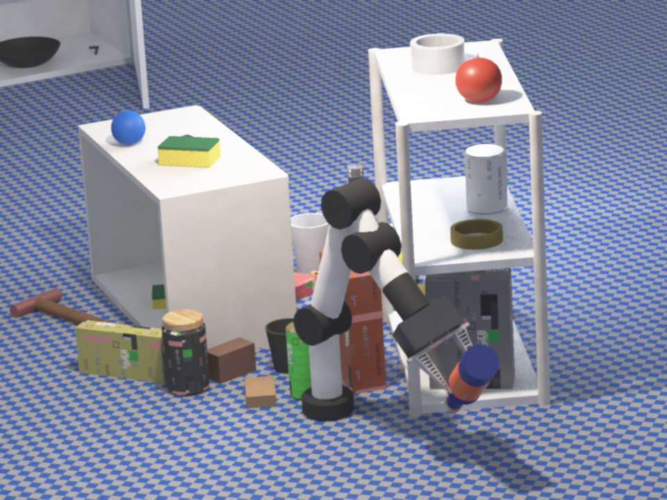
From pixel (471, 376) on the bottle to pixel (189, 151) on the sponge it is 0.9 metres.
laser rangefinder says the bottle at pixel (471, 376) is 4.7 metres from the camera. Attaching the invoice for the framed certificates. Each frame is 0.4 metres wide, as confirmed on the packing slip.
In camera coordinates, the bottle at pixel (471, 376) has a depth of 4.7 metres.
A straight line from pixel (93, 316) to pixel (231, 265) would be 0.4 metres long.
